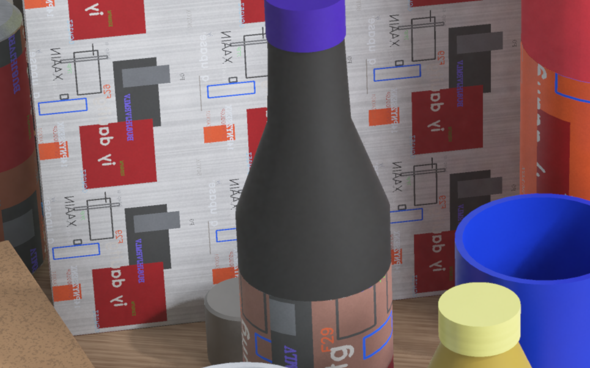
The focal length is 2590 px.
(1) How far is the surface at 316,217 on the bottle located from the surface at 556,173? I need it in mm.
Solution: 147
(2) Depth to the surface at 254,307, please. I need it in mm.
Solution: 1003
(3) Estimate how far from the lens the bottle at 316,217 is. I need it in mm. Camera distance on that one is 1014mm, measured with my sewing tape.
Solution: 1014
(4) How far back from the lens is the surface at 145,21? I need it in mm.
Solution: 1155
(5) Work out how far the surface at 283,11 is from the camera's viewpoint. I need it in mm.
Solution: 984
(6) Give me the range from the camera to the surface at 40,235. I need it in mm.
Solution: 1274
